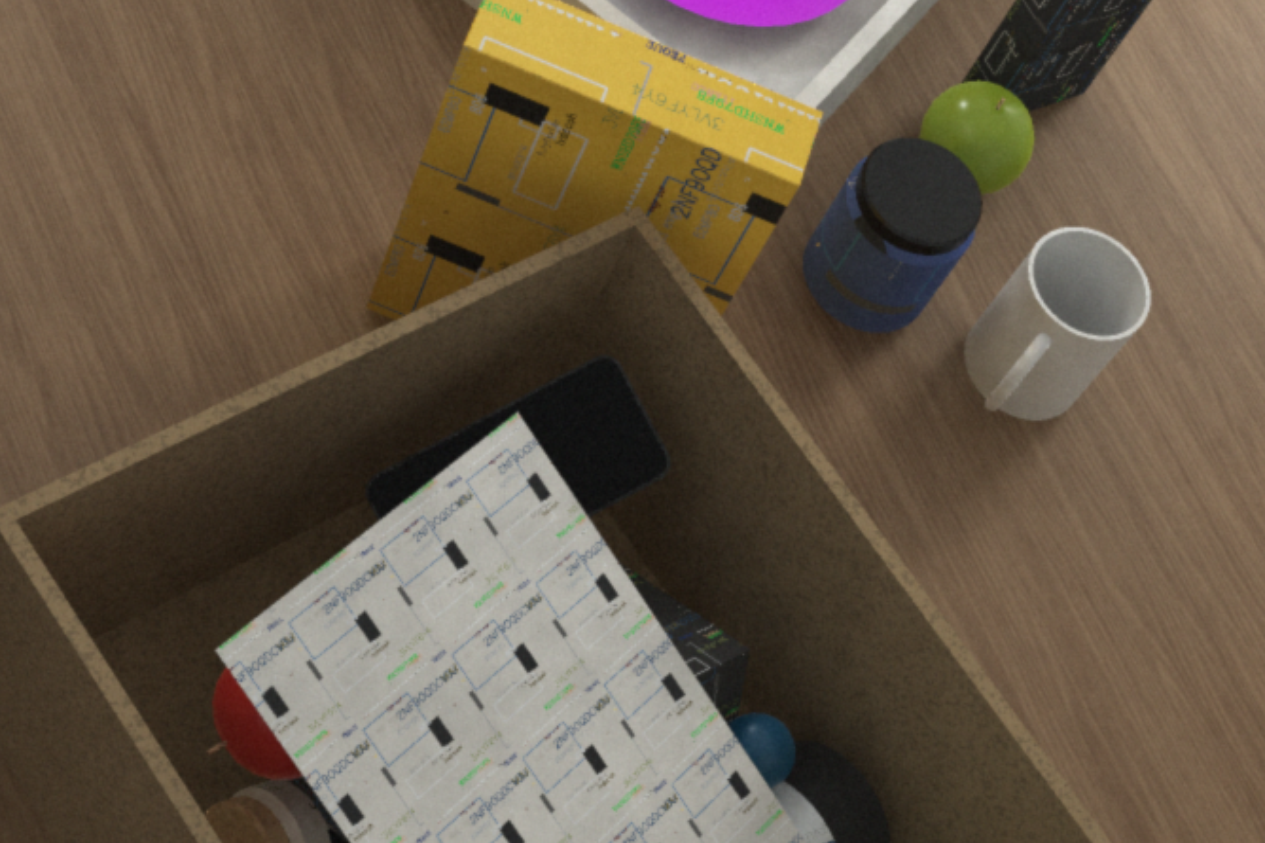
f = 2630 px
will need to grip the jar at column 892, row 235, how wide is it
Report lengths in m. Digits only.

0.08

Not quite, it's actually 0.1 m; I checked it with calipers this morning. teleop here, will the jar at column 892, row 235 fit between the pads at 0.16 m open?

Yes.

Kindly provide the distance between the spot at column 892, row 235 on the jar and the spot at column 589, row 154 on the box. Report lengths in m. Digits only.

0.32

